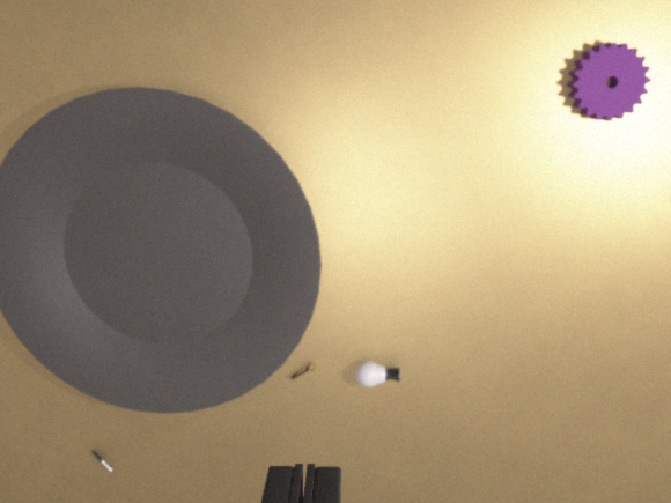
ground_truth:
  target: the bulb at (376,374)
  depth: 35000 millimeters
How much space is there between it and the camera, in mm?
35000 millimeters can't be right. It looks like about 473 millimeters.
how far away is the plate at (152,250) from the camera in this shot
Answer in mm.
Roughly 467 millimeters.
